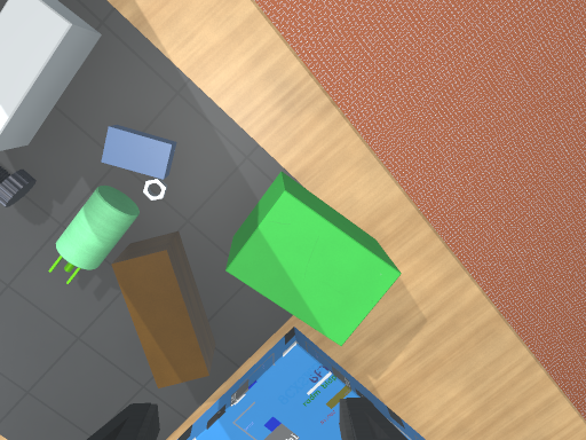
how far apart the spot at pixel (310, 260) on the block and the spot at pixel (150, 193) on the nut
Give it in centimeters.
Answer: Roughly 11.9 cm in a straight line.
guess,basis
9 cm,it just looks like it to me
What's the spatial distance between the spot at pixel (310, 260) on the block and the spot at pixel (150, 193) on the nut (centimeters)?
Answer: 11.9 cm
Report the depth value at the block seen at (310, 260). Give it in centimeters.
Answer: The camera is 26 cm from the block seen at (310, 260).
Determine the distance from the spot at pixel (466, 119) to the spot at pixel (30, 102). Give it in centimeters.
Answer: ~113.5 cm
